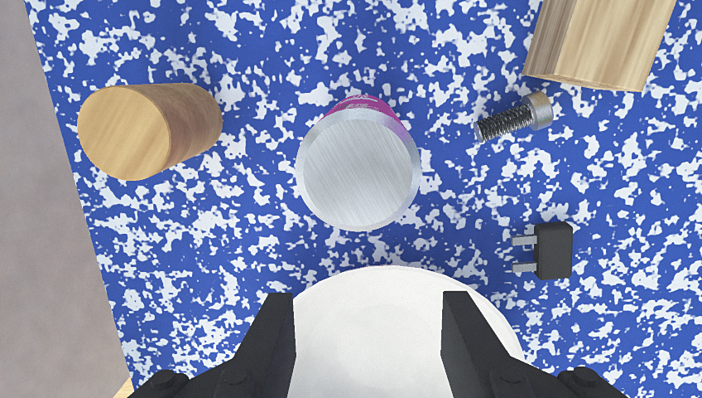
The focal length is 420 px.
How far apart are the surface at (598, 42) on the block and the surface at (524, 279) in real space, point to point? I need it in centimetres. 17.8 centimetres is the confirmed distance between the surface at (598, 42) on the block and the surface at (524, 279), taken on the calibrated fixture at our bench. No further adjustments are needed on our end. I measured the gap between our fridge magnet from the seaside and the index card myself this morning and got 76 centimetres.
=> 17.8 centimetres
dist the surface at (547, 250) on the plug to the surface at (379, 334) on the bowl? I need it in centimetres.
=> 14.5 centimetres
